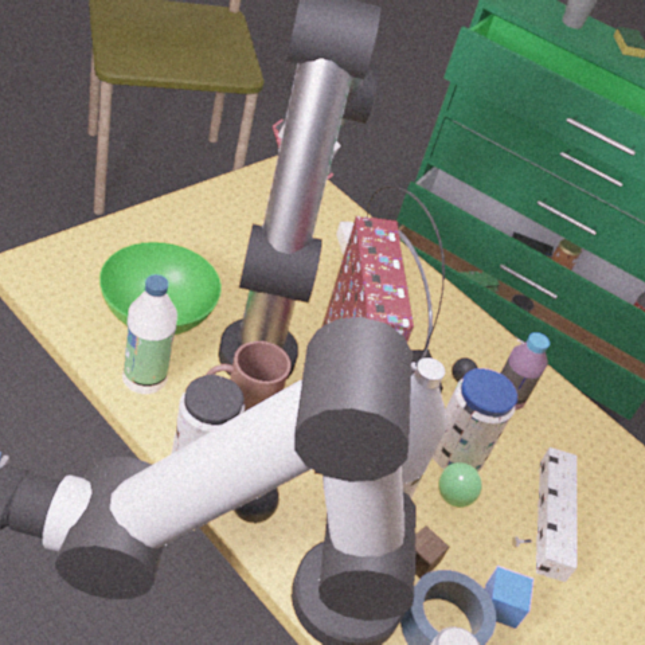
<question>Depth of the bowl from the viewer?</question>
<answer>roughly 1.46 m</answer>
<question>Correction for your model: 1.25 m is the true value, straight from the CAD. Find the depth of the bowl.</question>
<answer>1.25 m</answer>
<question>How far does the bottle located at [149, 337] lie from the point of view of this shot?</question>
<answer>roughly 1.06 m</answer>
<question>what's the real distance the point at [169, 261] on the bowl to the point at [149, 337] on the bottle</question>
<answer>roughly 0.21 m</answer>
